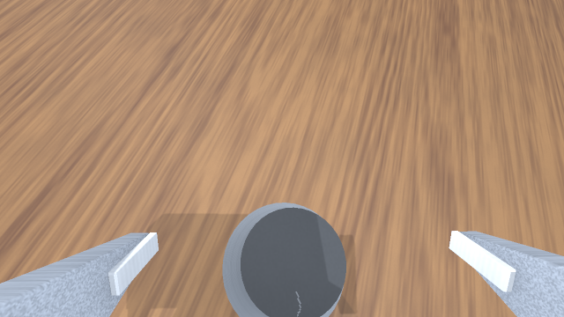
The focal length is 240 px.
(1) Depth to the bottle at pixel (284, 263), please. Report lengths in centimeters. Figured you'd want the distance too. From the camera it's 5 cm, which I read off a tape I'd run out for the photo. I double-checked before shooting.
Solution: I'll go with the given 5 cm.
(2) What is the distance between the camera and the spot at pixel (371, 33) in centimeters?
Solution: 20 cm.
